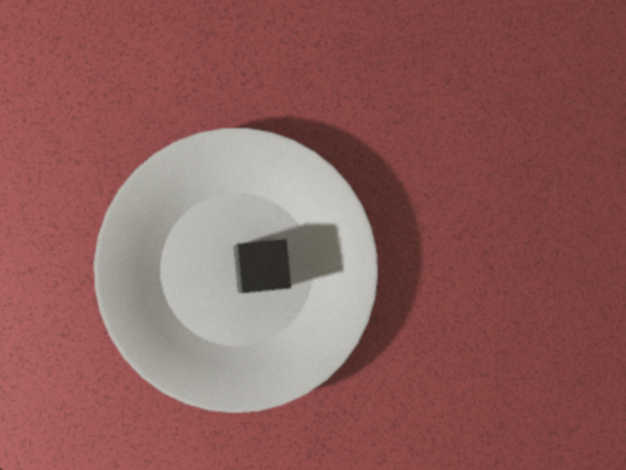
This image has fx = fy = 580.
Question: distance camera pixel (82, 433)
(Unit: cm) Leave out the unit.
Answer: 36

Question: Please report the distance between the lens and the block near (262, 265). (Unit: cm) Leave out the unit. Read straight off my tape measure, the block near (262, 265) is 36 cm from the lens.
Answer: 36

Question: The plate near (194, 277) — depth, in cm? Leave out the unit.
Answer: 38.1

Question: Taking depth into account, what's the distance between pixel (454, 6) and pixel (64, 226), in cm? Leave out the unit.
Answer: 32.2

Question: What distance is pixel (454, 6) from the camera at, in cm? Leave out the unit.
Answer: 44.2

